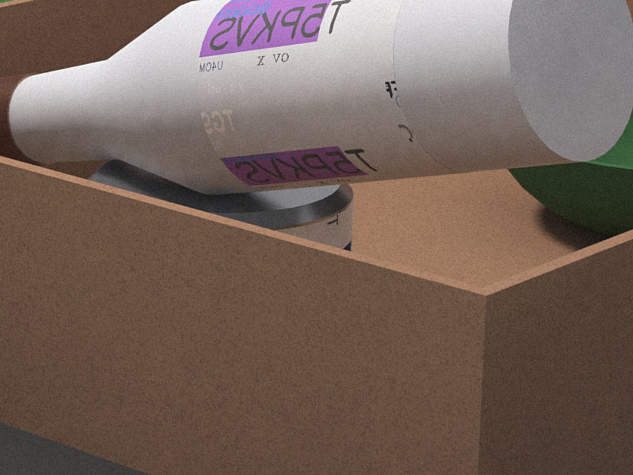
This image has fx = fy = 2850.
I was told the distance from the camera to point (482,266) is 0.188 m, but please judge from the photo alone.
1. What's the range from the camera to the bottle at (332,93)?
0.802 m
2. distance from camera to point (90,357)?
0.763 m
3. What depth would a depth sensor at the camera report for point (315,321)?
0.709 m
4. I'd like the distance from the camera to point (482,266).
0.93 m
